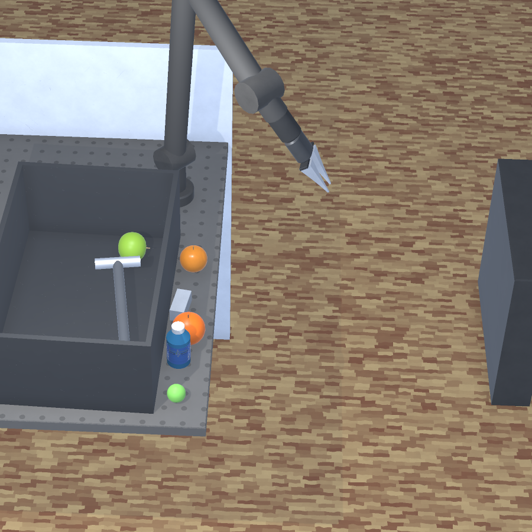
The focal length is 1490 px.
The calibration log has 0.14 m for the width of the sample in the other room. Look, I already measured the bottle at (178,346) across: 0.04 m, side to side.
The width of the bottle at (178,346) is 0.04 m.
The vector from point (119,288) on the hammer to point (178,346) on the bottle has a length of 0.18 m.
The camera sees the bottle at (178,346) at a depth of 2.58 m.
